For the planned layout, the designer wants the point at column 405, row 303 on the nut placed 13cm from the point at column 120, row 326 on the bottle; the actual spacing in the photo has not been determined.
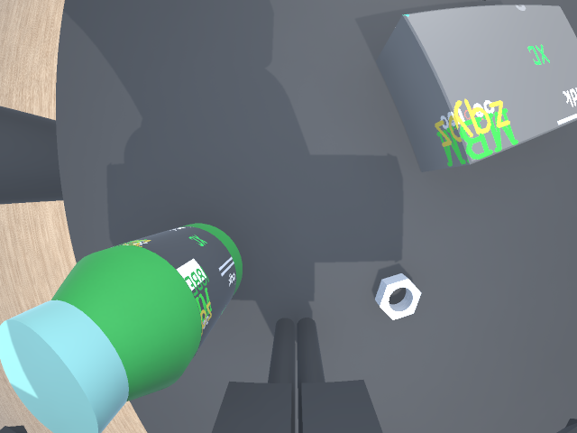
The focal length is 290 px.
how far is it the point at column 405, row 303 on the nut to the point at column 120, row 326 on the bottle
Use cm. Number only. 12.8
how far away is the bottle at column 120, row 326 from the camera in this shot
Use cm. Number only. 5.2
